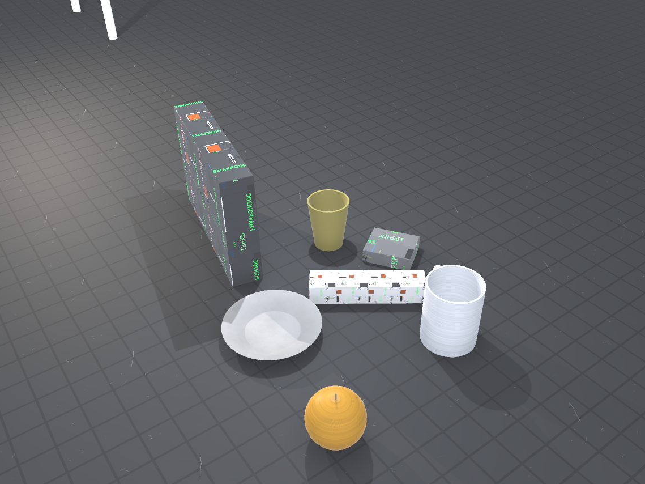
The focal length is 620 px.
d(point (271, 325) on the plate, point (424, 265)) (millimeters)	304
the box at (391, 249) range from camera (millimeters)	1110
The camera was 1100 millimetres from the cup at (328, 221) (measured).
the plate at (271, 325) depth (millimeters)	992
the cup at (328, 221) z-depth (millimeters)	1100
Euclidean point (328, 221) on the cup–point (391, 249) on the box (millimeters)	122
